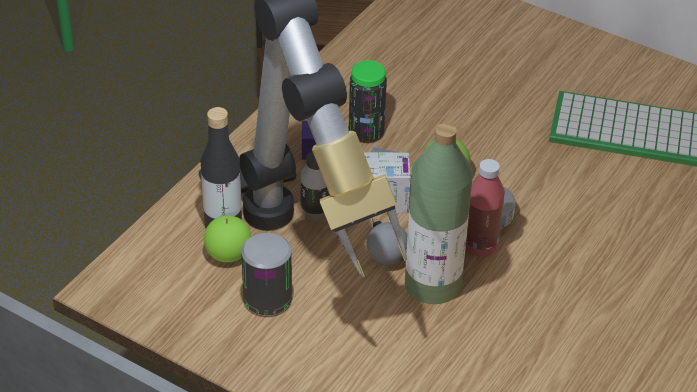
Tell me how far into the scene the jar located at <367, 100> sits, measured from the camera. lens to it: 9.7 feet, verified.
9.7 feet from the camera.
